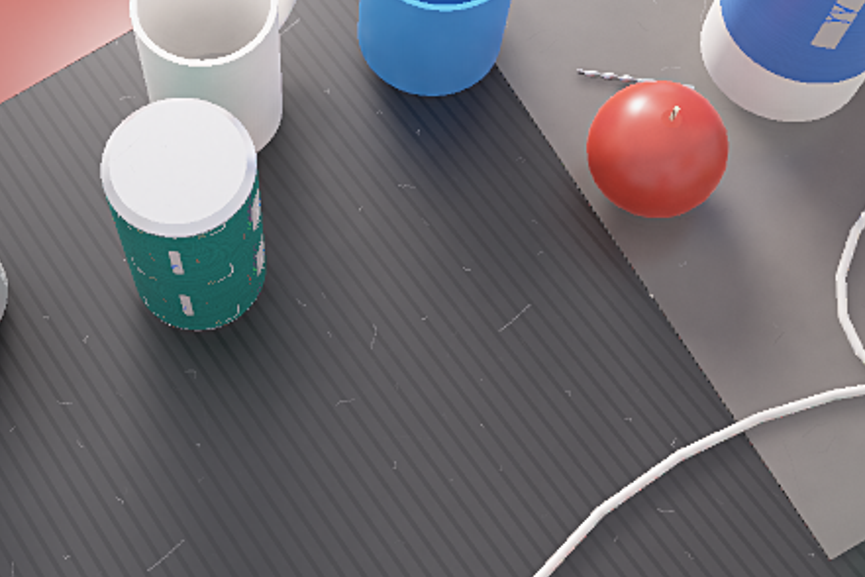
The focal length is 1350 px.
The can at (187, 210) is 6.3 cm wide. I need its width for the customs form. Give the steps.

Real size = 6.3 cm (your figure)
So the width is 6.3 cm.
